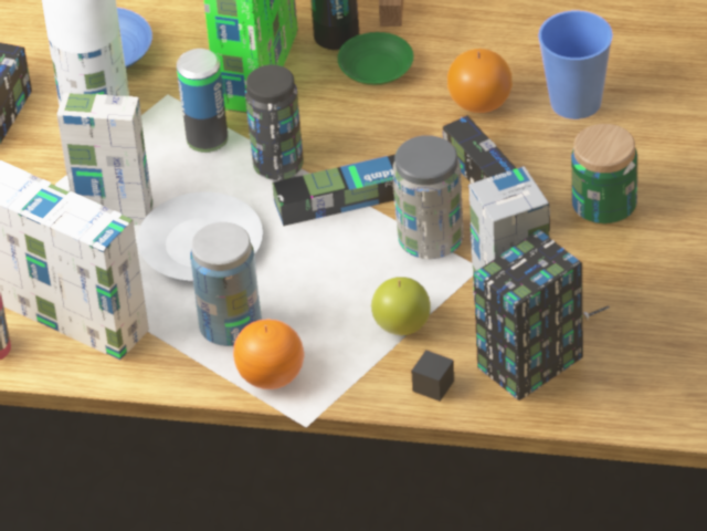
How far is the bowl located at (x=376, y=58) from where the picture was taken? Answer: Around 4.2 meters
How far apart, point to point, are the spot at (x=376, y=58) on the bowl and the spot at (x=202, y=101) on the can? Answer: Around 0.28 meters
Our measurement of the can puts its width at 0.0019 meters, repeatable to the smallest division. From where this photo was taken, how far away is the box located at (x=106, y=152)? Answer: Around 3.92 meters
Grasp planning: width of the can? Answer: That 0.0019 meters doesn't fit this picture. I'd estimate 0.05 meters.
